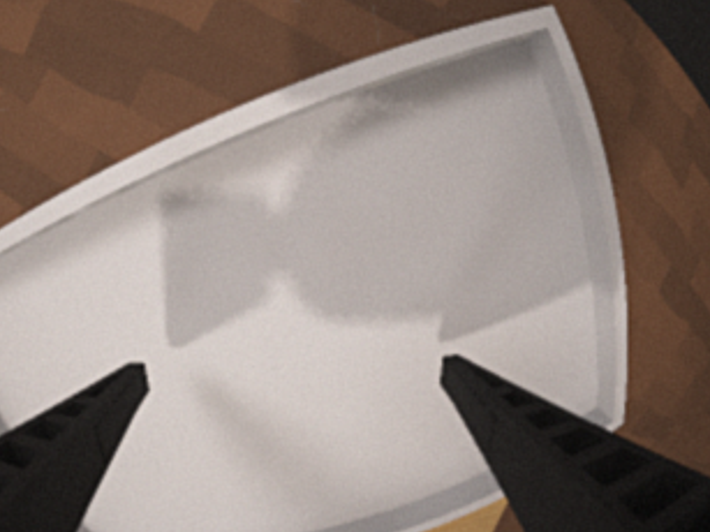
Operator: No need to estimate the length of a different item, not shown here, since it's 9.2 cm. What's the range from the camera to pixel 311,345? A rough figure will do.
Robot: ~13 cm
